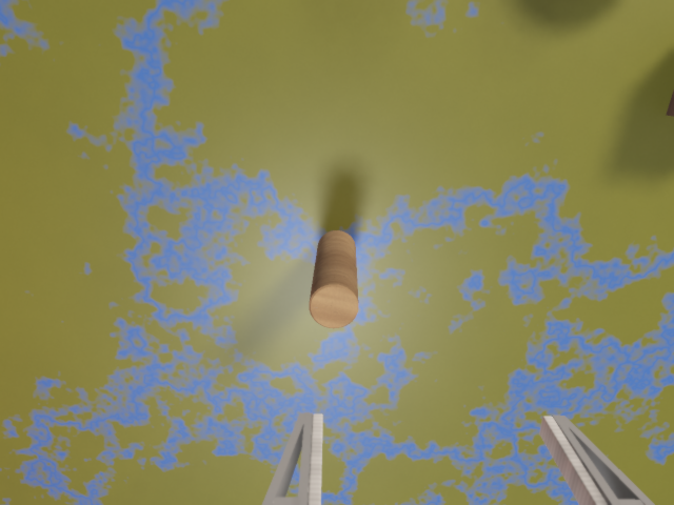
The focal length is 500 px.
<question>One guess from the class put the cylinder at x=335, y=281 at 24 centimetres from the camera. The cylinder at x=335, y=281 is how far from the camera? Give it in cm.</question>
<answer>20.2 centimetres.</answer>
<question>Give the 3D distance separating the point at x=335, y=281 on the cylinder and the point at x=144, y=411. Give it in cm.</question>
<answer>18.1 centimetres.</answer>
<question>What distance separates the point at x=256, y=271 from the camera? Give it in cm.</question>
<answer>27.1 centimetres.</answer>
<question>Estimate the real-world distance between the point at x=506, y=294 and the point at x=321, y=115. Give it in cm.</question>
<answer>13.9 centimetres.</answer>
